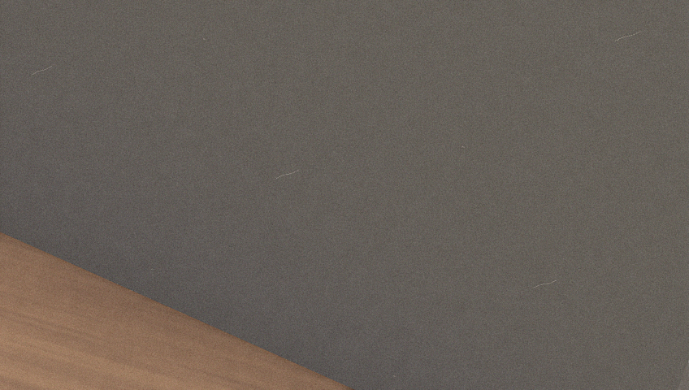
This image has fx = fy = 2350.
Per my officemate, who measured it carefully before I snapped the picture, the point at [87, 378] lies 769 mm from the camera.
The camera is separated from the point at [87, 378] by 769 mm.
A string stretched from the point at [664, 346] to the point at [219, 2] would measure 178 mm.
